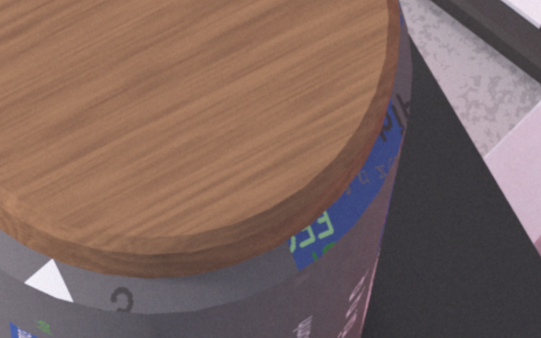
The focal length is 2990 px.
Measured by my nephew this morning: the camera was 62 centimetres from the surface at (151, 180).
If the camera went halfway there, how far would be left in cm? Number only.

31

